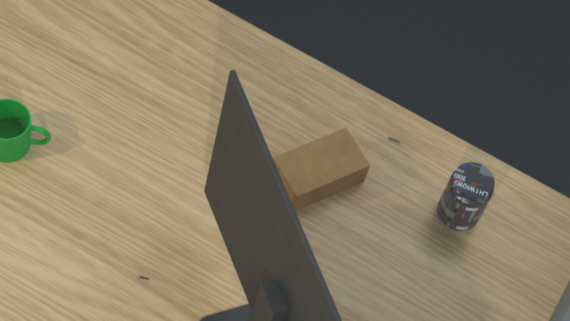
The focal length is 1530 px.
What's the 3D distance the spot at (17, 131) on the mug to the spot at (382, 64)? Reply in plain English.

Approximately 144 cm.

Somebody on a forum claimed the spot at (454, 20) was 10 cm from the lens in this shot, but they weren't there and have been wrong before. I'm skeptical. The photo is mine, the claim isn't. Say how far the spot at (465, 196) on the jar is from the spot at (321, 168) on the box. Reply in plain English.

Somewhere around 26 cm.

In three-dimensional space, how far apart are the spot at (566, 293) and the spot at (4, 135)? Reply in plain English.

That's roughly 104 cm.

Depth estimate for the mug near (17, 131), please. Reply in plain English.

It's about 278 cm away.

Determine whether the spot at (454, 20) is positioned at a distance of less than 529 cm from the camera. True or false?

true

